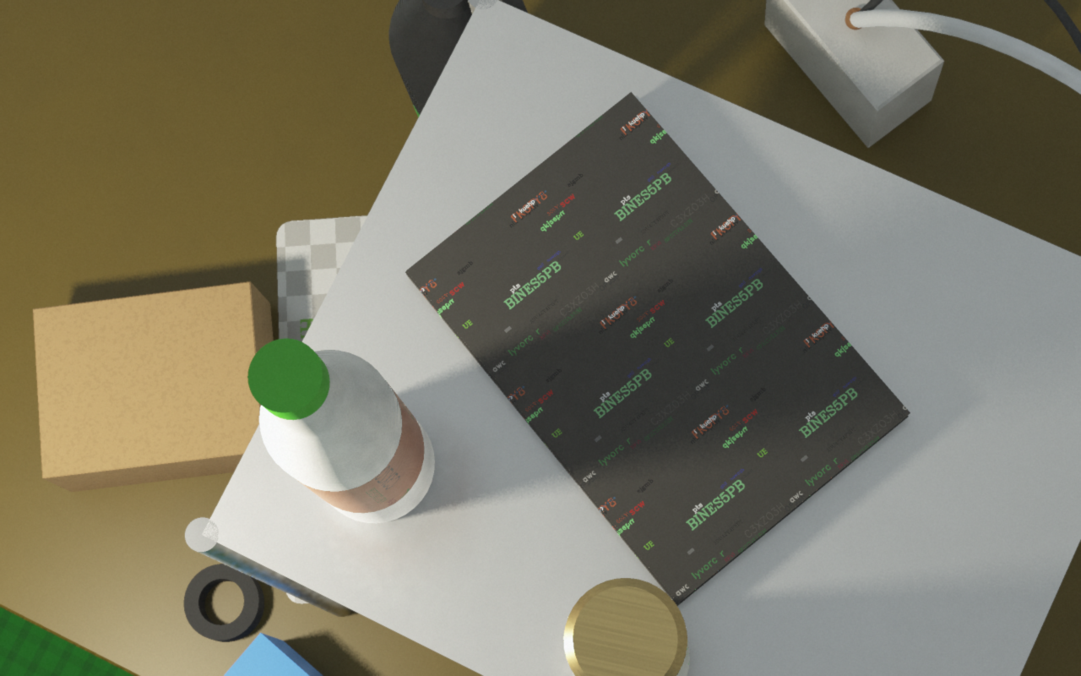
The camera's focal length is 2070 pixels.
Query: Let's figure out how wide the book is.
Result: 14.9 centimetres.
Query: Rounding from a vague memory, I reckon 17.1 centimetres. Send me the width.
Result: 14.9 centimetres.
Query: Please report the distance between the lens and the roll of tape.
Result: 143.6 centimetres.
